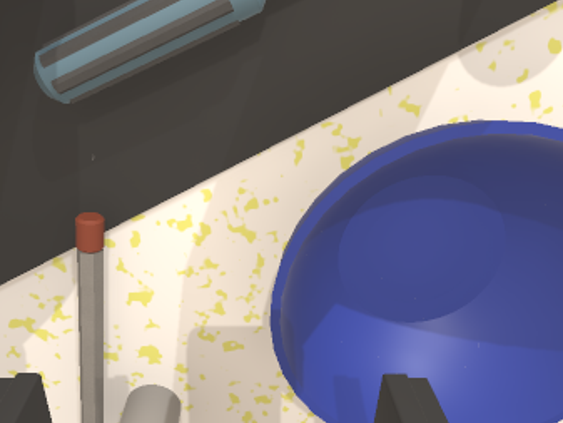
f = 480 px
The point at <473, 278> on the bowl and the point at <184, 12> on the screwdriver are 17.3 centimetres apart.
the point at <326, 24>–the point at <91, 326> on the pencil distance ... 17.1 centimetres
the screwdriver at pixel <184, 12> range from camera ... 16.8 centimetres
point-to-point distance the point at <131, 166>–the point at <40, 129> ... 4 centimetres
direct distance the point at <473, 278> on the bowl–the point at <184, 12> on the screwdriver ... 17.3 centimetres
